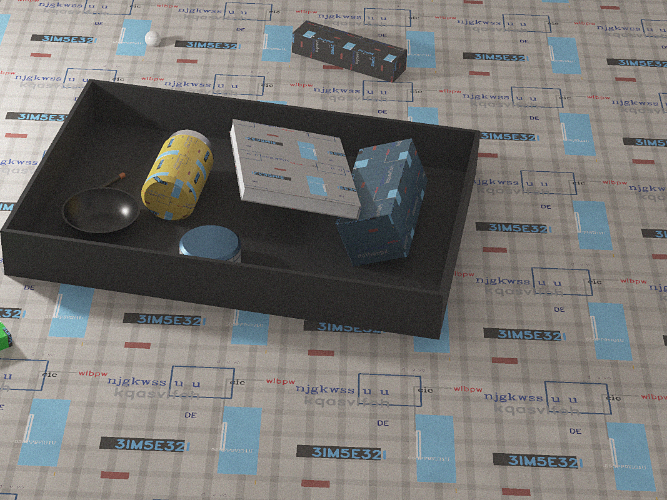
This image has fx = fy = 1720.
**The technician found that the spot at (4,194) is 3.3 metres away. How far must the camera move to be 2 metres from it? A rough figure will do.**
1.3 metres

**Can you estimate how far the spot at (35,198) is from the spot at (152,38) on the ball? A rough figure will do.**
0.7 metres

